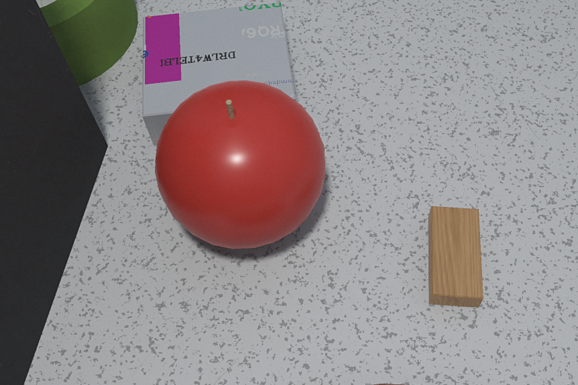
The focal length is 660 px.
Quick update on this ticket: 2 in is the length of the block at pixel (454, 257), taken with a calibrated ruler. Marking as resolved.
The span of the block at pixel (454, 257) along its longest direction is 2 in.
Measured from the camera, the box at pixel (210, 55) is 15 in away.
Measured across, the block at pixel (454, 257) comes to 1 in.
